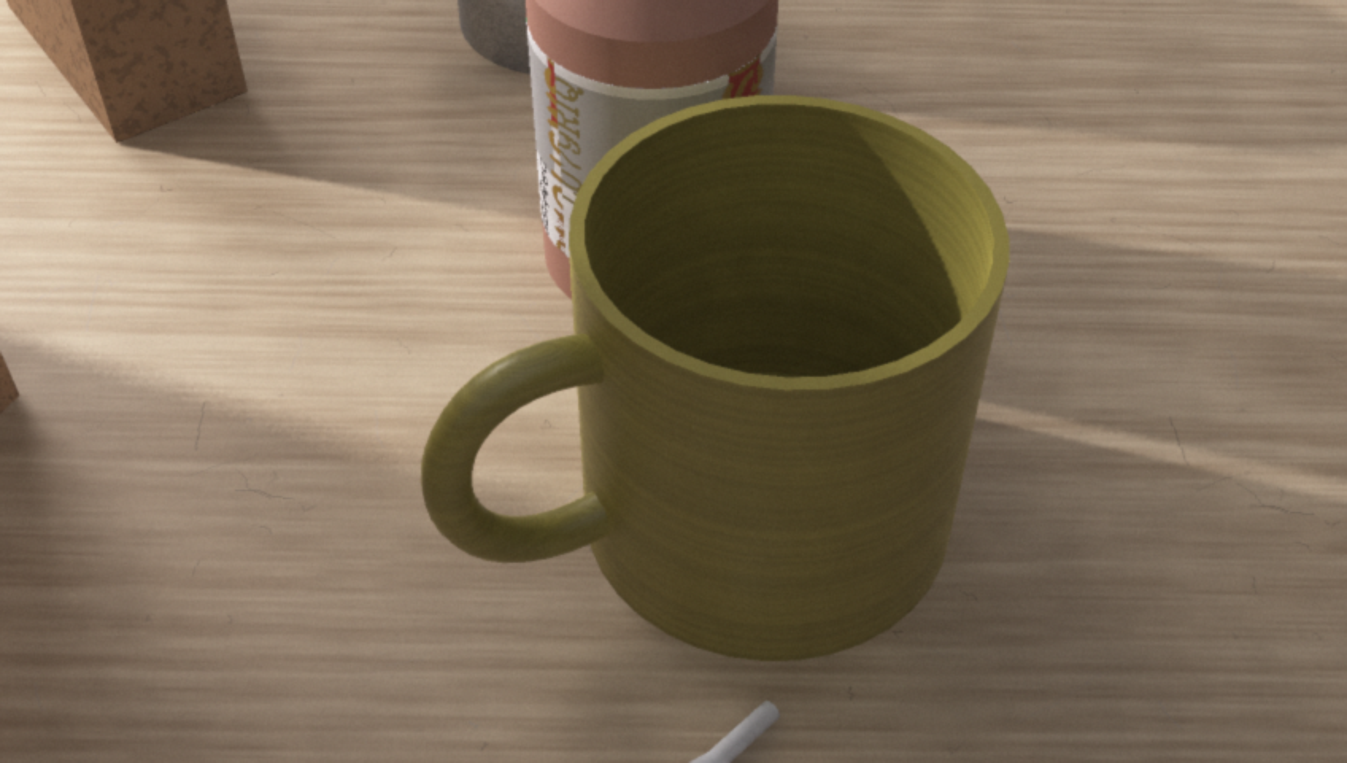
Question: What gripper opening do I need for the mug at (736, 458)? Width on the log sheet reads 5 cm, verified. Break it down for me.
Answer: Actual size = 5.0 cm (given)
No estimate is needed, so the answer is 5.0 cm.
